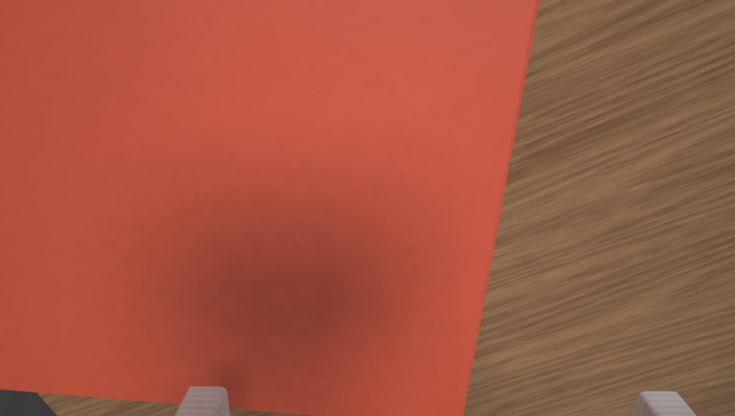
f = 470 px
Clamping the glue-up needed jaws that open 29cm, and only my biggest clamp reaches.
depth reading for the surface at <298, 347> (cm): 10.4
